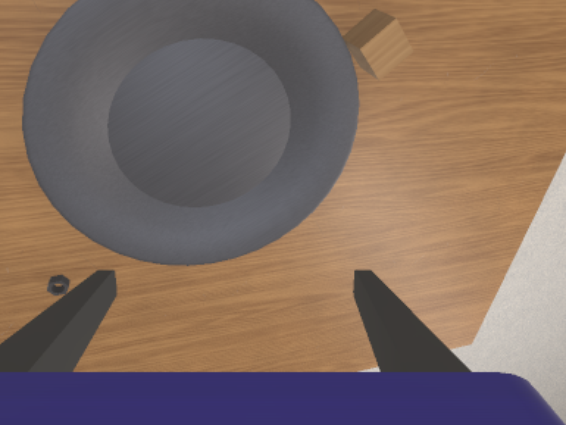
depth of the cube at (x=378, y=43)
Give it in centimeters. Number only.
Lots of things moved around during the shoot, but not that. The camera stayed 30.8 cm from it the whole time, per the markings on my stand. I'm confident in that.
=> 30.8
